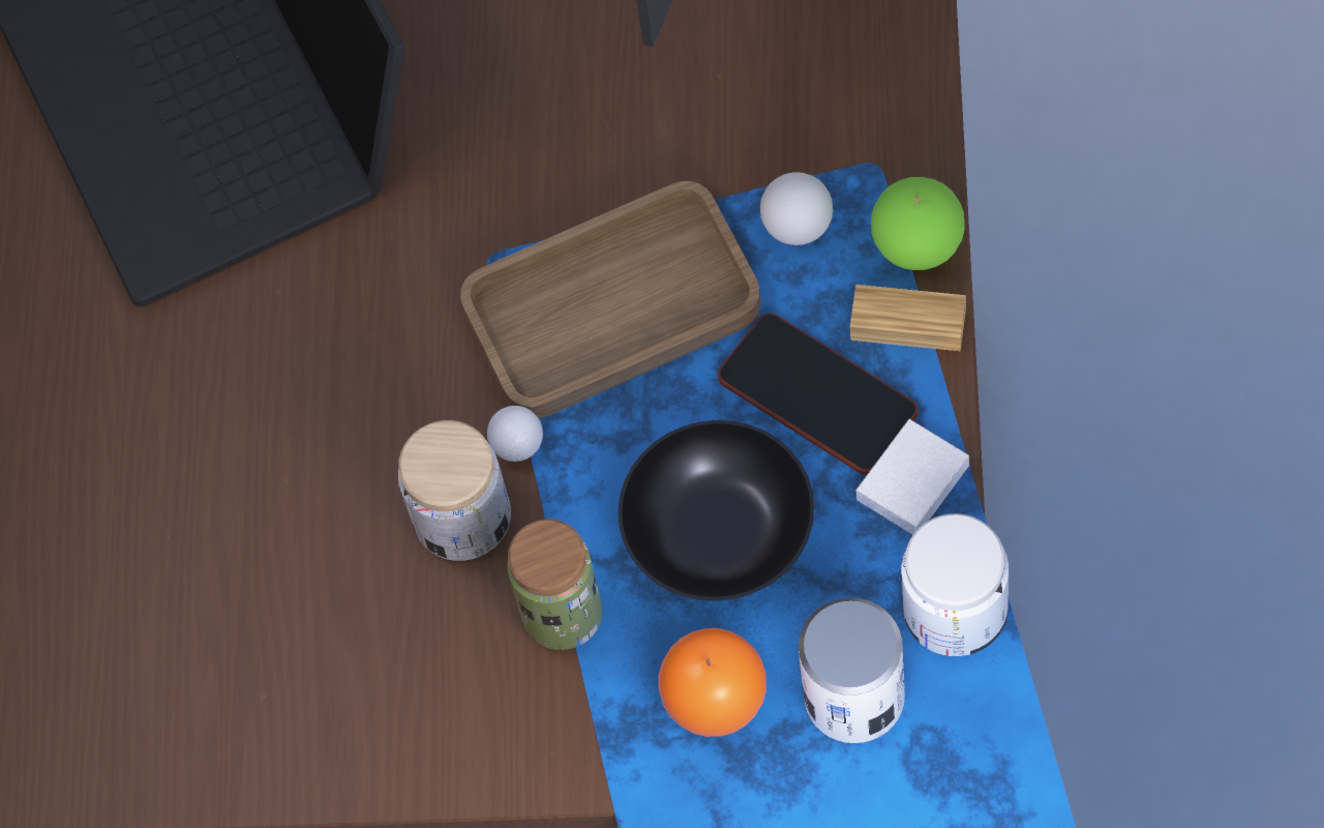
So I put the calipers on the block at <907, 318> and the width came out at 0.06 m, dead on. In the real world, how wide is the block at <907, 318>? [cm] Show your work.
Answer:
True size: about 6.0 cm (given)
So the width is 6.0 cm.
